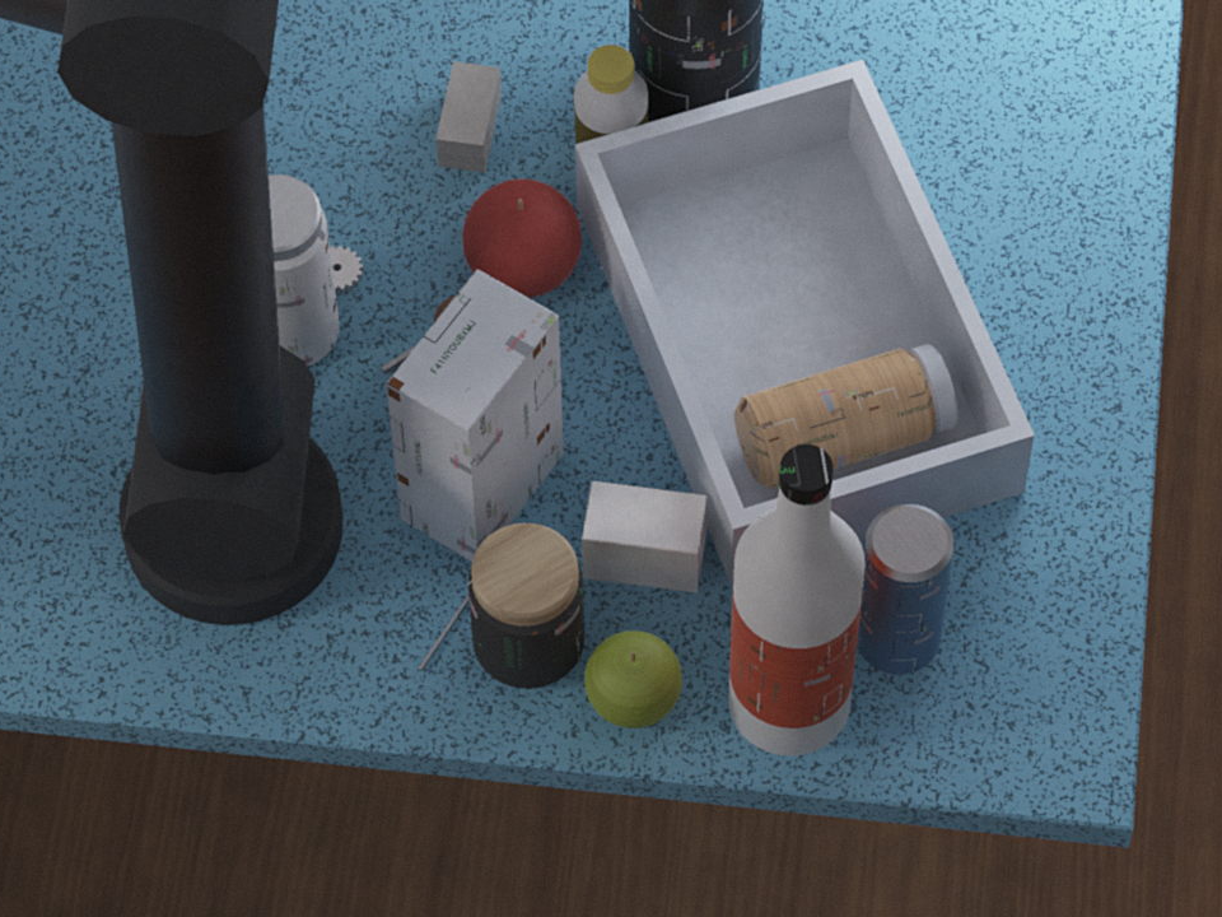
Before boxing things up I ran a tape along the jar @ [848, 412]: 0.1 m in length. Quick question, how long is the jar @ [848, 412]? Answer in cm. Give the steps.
Actual size = 10.0 cm (given)
No estimate is needed, so the answer is 10.0 cm.
